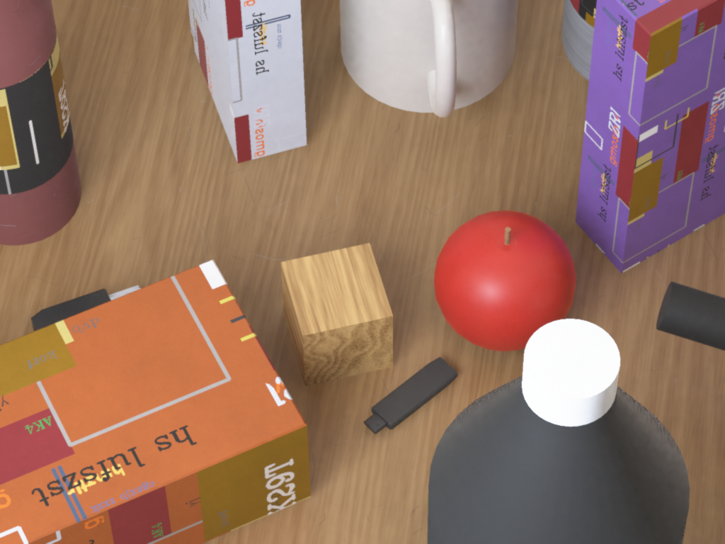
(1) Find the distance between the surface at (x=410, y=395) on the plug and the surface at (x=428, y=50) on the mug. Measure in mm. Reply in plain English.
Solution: Straight-line distance, the surface at (x=410, y=395) on the plug to the surface at (x=428, y=50) on the mug: 171 mm.
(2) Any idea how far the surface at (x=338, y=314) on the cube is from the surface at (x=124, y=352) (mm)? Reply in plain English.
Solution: In the real scene, the surface at (x=338, y=314) on the cube and the surface at (x=124, y=352) are separated by 98 mm, point to point.
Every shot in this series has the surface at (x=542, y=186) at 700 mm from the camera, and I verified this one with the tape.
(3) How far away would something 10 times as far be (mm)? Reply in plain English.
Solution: Going by the figure you gave, it's 7000 mm.
